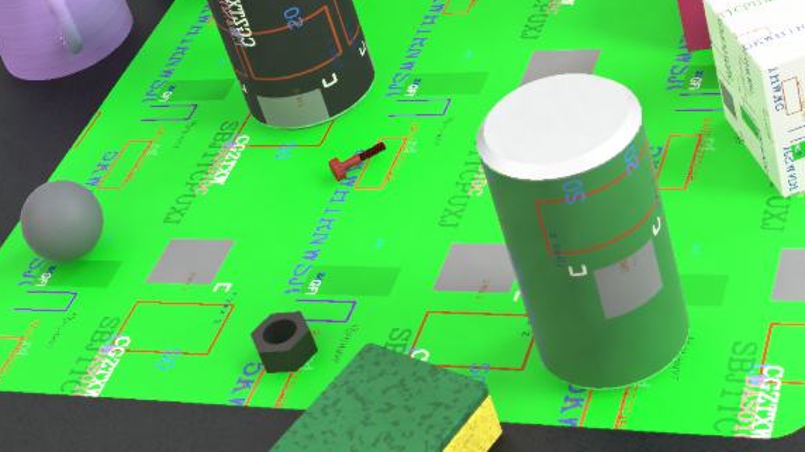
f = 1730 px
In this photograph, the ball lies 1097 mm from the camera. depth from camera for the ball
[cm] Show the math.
Depth = 109.7 cm (as stated)
So the depth is 109.7 cm.
